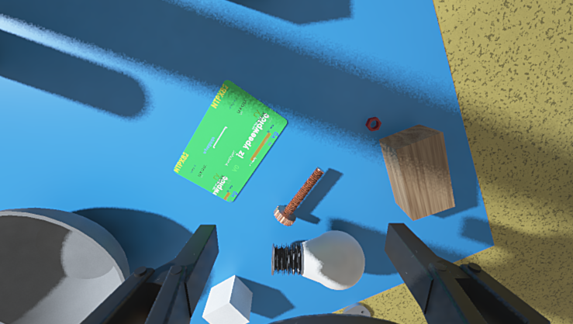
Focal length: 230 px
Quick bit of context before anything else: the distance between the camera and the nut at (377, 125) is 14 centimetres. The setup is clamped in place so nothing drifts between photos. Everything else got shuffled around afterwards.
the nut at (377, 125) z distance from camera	14 centimetres
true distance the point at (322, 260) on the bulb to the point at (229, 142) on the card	9.3 centimetres
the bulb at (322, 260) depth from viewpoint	14.1 centimetres
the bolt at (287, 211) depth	15 centimetres
